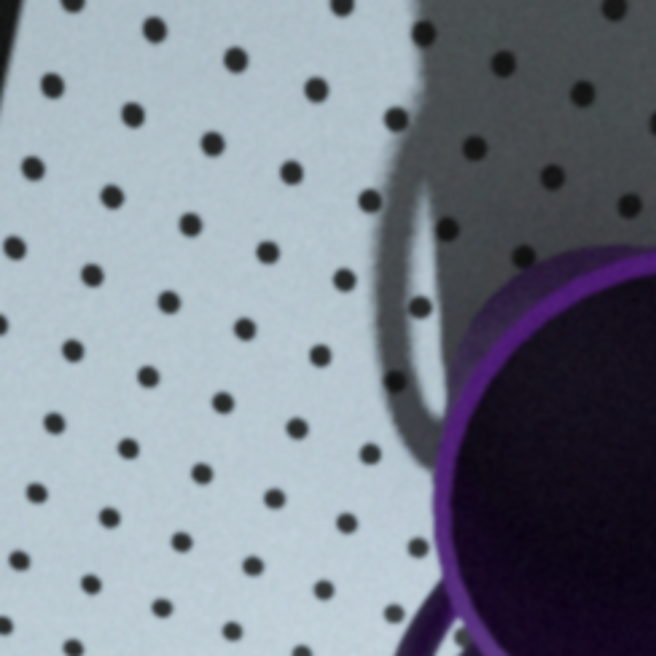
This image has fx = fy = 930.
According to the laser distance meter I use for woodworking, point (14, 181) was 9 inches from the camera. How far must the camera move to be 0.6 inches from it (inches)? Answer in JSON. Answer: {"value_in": 8.4}
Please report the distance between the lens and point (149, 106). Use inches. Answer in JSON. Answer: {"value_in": 8.8}
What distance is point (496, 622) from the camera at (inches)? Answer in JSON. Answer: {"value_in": 5.6}
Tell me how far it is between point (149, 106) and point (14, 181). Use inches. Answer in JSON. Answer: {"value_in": 1.4}
